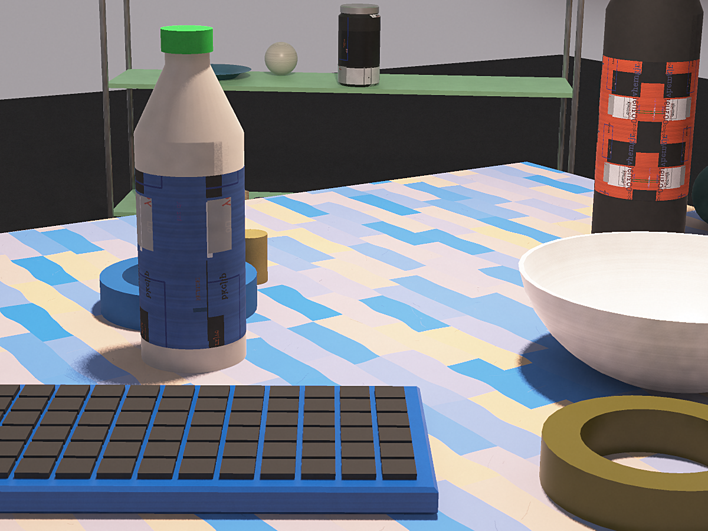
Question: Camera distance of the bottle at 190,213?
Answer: 75.5 centimetres

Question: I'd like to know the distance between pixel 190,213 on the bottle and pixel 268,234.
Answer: 33.5 centimetres

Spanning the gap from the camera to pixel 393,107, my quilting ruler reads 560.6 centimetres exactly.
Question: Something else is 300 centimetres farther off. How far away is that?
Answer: 860.6 centimetres

